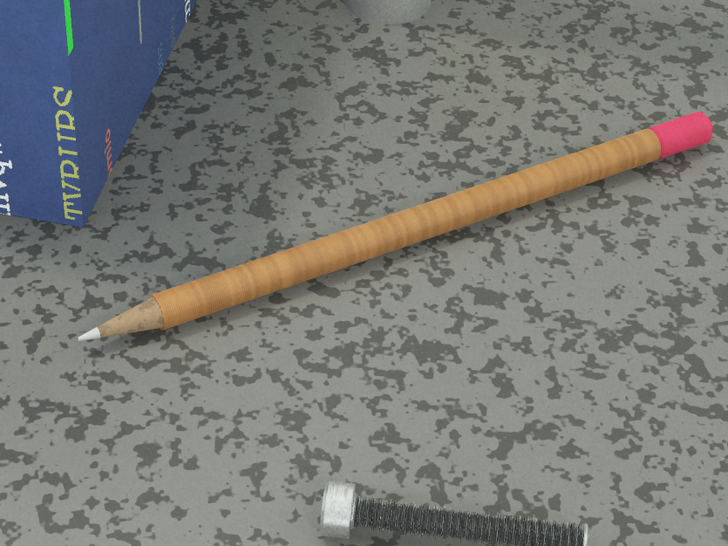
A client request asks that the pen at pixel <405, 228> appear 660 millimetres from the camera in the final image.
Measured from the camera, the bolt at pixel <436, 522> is 282 millimetres away.
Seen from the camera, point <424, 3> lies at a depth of 403 millimetres.
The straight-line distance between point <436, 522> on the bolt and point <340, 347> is 50 millimetres.
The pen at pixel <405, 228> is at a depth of 338 millimetres.
